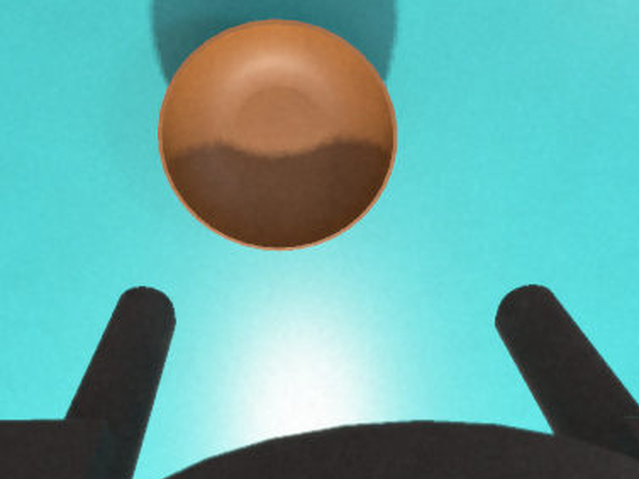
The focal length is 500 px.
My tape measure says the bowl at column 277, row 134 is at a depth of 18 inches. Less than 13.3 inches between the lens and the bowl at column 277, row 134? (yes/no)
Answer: no
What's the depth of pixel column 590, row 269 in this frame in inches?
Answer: 21.9 inches
